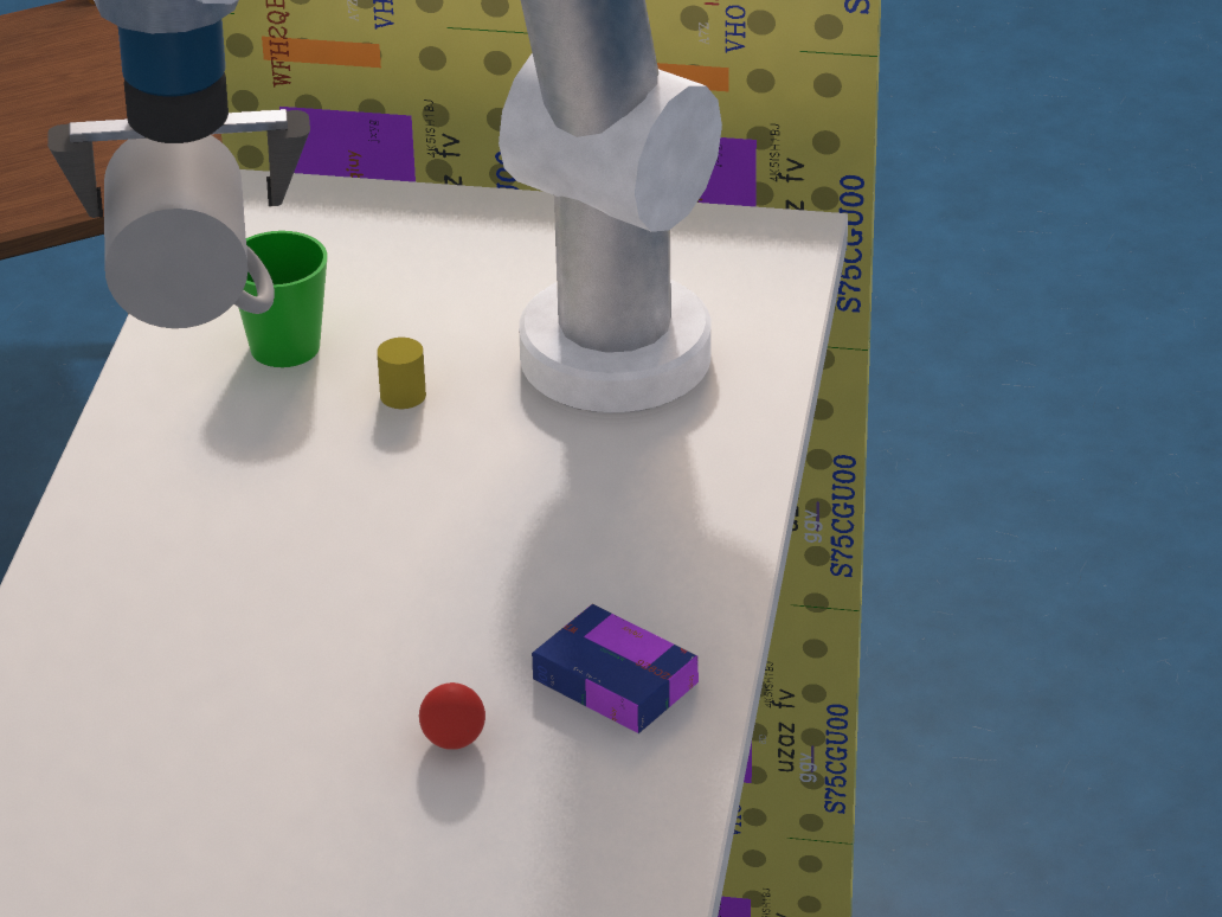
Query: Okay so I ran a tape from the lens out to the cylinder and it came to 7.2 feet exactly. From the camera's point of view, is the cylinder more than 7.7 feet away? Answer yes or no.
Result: no
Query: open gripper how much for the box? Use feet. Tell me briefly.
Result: 0.3 feet
